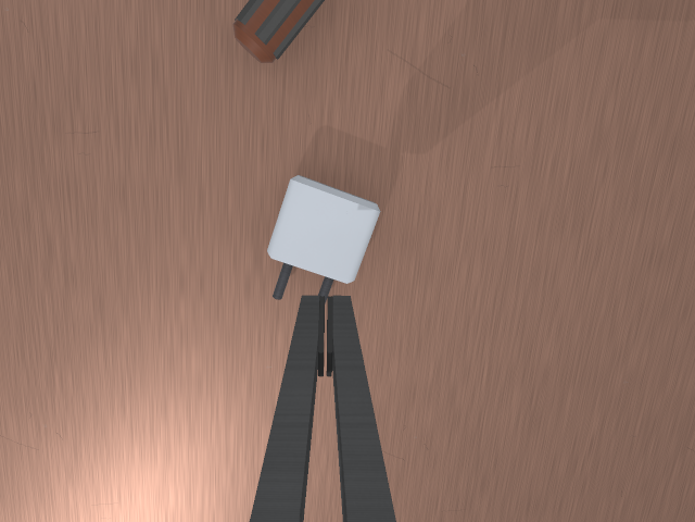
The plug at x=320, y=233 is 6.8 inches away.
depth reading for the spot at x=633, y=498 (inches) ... 9.2
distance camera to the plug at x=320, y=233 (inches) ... 6.8
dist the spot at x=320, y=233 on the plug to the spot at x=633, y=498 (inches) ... 9.4
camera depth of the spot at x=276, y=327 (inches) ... 7.8
